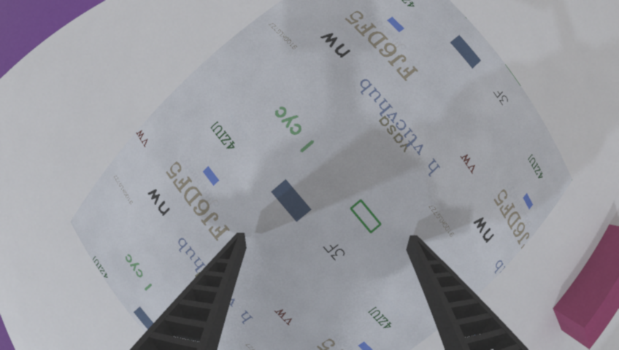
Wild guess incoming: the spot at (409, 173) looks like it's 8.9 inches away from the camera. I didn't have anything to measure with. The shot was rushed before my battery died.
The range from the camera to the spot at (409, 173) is 5.3 inches.
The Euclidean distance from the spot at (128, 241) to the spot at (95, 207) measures 1.4 inches.
